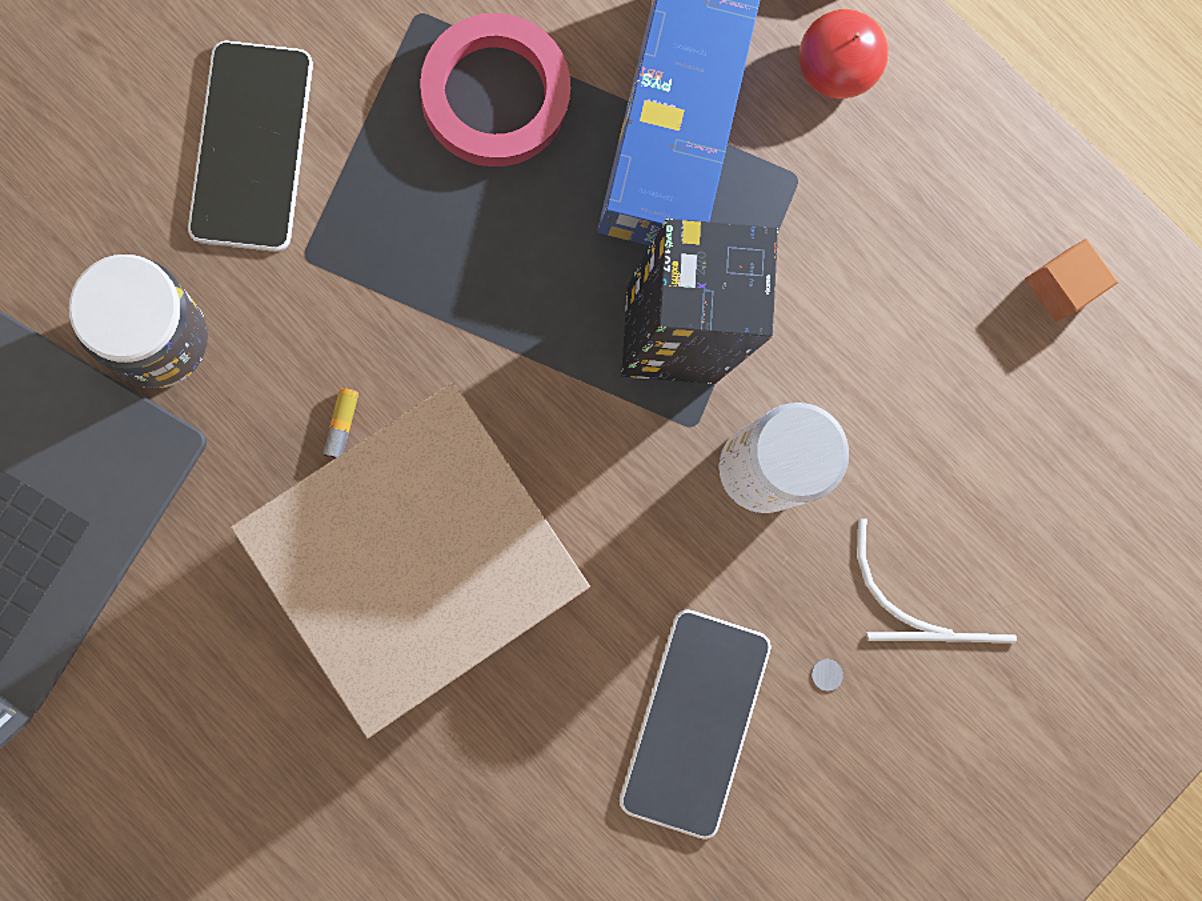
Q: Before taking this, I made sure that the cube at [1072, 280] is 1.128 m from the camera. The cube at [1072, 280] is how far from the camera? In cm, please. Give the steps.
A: Distance ≈ 112.8 cm (your figure)
Answer: 112.8 cm
